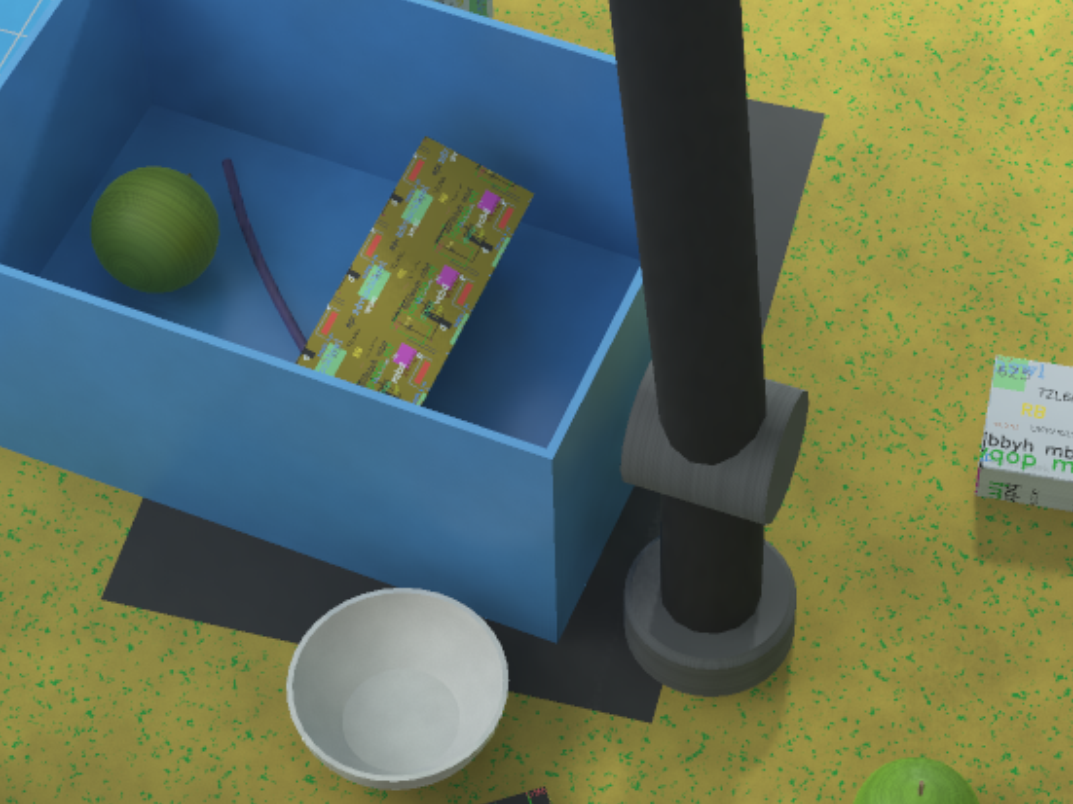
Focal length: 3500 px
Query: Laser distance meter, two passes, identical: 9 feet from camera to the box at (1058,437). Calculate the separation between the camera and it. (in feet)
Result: 9
